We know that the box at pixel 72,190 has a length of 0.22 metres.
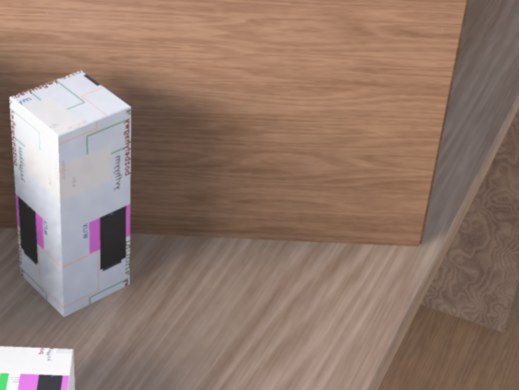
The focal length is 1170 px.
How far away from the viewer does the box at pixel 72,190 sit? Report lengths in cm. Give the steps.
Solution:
Actual size ≈ 22.0 cm (your figure)
Edges: (68, 75), (82, 307)
Size in the image = sqrt((82 - 68)^2 + (307 - 75)^2) = 232 px
Distance from the camera = focal length * actual size / size in the image = 1170 * 22.0 / 232 = 110.9 cm
